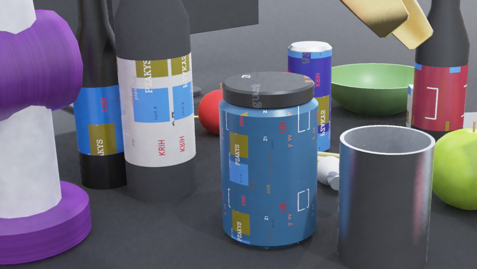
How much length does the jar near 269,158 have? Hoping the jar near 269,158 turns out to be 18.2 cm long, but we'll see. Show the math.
Distance ≈ 57.5 cm
Edges: (268, 71), (268, 249)
Apparent size = 249 - 71 = 178 px
Focal length ≈ 650 px
Real size = distance × apparent size / focal length = 57.5 × 178 / 650 = 15.7 cm
